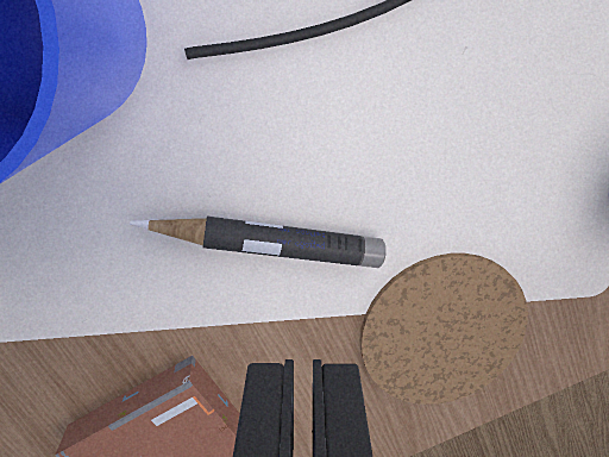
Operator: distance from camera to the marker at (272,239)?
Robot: 22.1 centimeters
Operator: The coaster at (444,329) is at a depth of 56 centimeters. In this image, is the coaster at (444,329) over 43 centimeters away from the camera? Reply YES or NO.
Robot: YES
